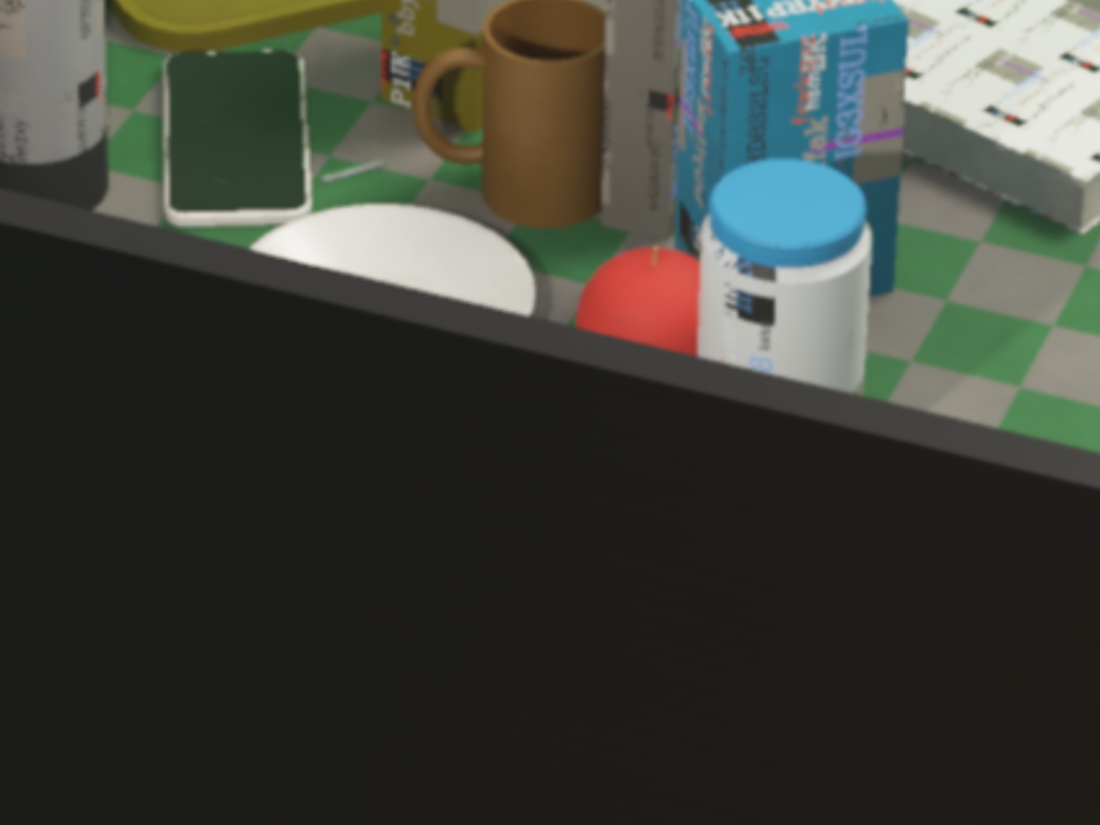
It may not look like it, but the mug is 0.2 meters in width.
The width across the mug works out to 0.2 meters.
